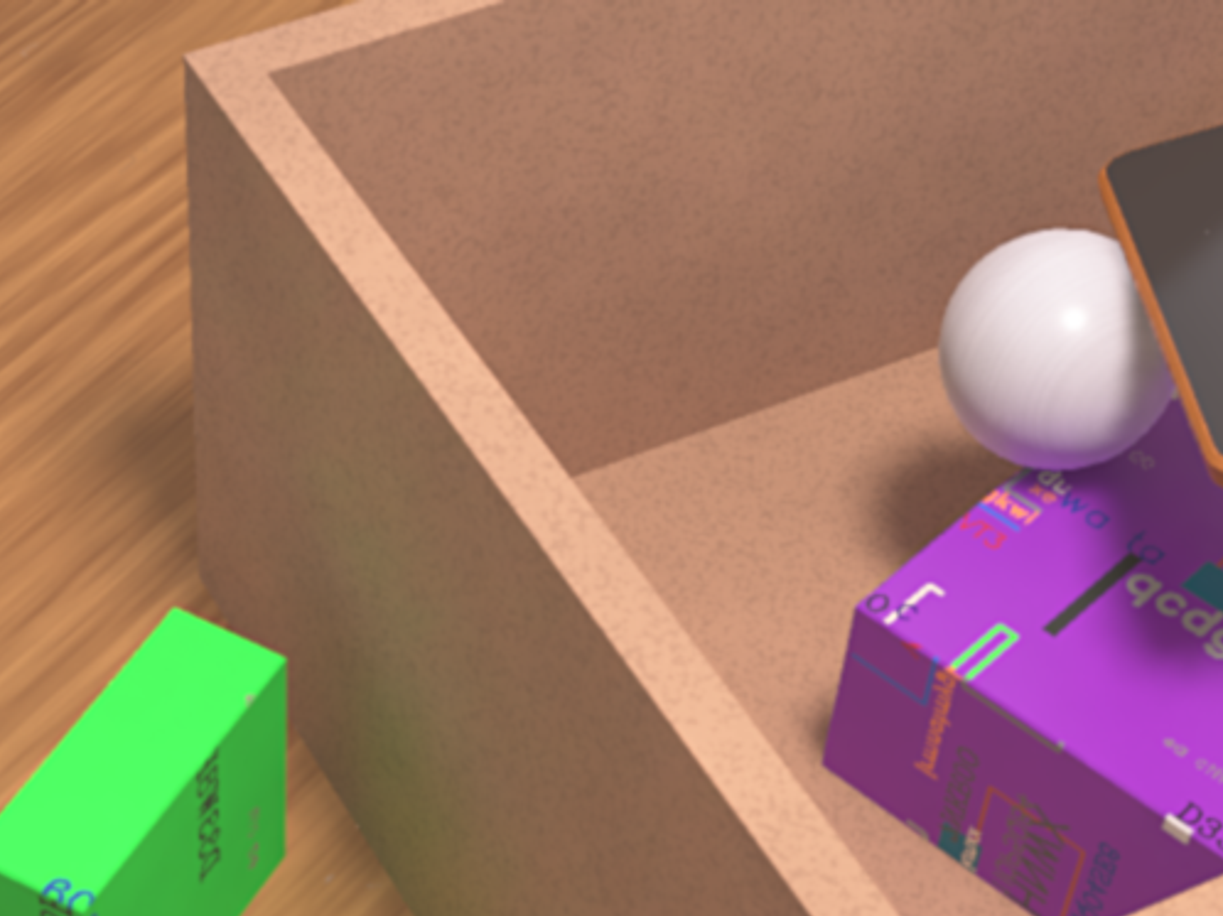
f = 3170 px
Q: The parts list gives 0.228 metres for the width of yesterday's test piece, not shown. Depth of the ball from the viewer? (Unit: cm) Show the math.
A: True size ≈ 4.9 cm
Endpoints: (945, 394), (1144, 316)
Size in pixels = √((1144 - 945)² + (394 - 316)²) = 214 px
Depth = focal length · true size / size in pixels = 3170 · 4.9 / 214 = 72.6 cm
